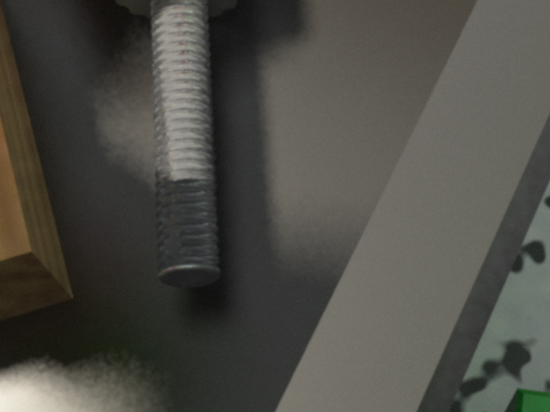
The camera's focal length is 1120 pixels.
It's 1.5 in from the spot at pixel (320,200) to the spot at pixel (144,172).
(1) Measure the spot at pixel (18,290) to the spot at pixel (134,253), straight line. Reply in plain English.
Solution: Straight line: 1 in.
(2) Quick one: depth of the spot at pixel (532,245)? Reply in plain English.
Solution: The depth is 9.1 in.
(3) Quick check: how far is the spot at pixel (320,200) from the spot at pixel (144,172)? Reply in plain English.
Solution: I get 1.5 in.
